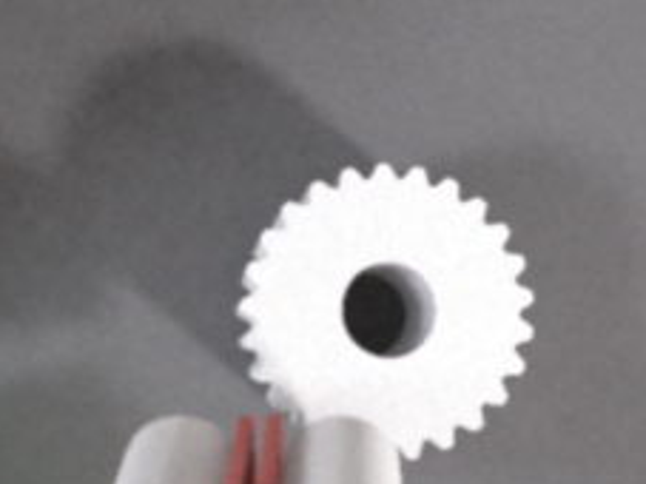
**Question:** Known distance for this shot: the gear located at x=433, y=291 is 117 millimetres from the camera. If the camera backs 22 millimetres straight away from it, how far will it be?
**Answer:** 139 millimetres

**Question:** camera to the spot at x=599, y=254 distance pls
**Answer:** about 137 millimetres

